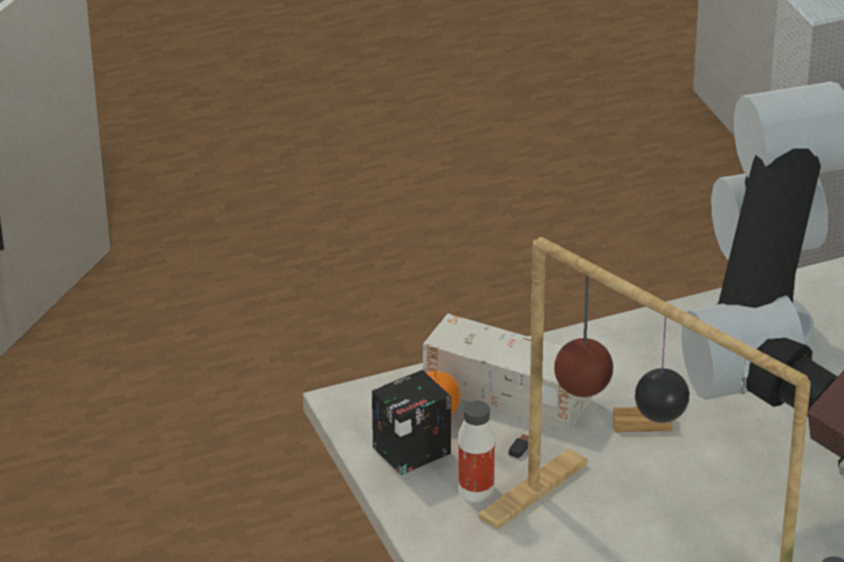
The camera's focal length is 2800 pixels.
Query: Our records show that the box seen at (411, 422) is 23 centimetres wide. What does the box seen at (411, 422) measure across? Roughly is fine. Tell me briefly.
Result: 23 centimetres
